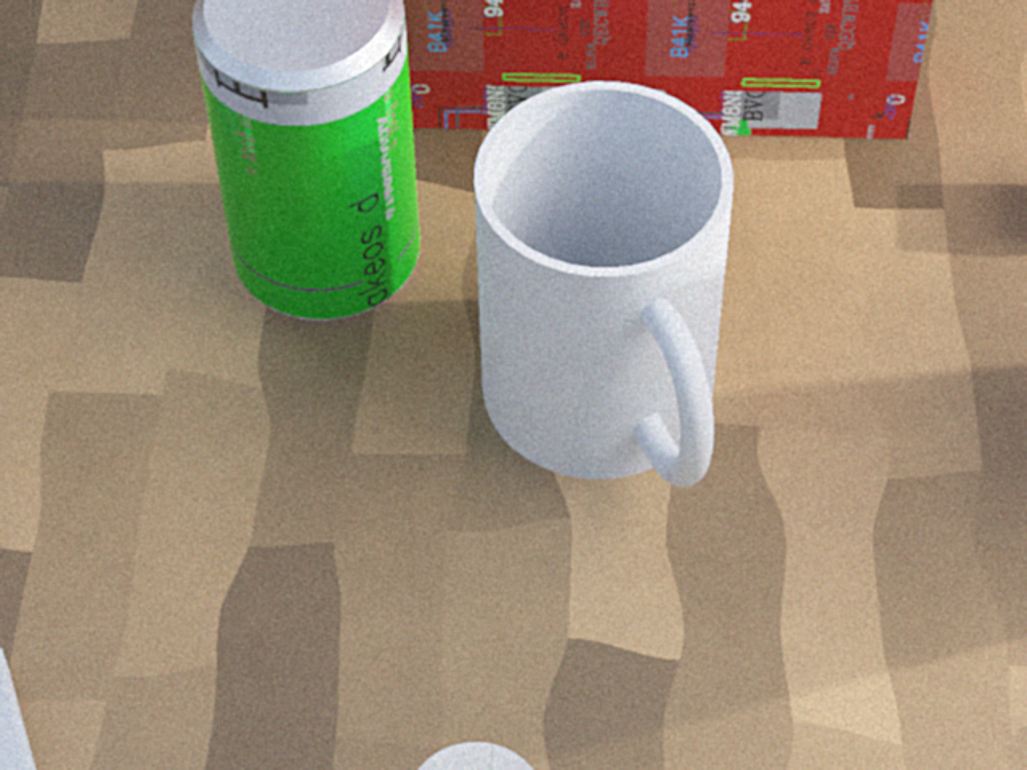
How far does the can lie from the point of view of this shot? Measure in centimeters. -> 72.2
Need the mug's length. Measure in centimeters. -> 13
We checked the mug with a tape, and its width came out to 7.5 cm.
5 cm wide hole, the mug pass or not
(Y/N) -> N
